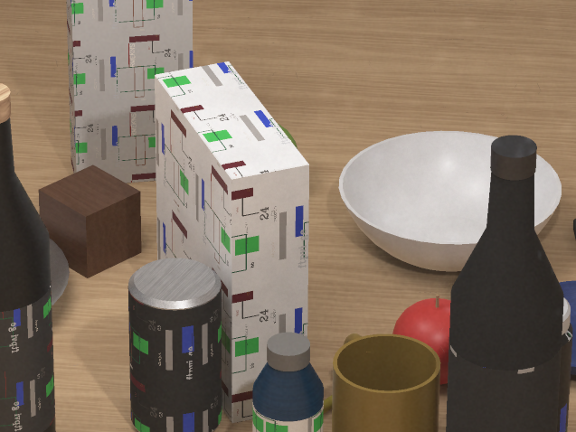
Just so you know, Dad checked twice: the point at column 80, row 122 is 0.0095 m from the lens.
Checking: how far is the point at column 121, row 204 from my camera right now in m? Its depth is about 2.76 m.
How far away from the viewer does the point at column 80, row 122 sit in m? That 0.0095 m doesn't fit this picture. I'd estimate 2.86 m.
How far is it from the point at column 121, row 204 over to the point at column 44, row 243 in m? My estimate is 0.31 m.
